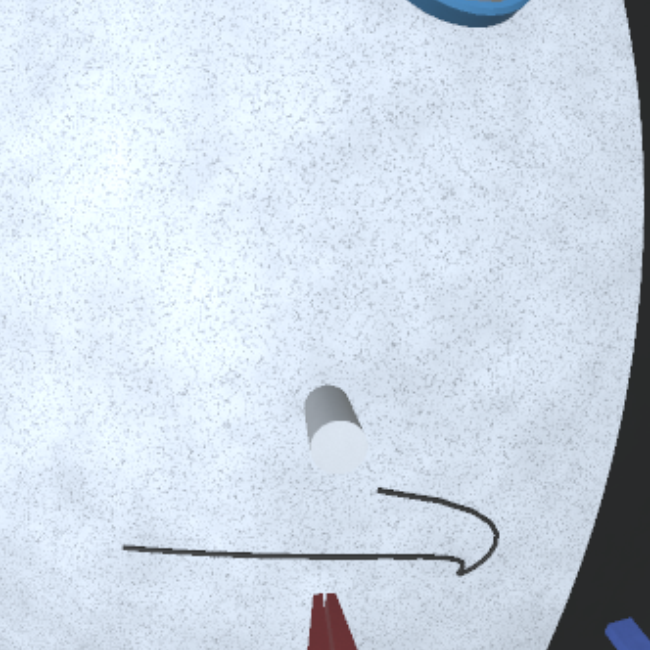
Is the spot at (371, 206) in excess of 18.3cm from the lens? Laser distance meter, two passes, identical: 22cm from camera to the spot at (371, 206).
yes

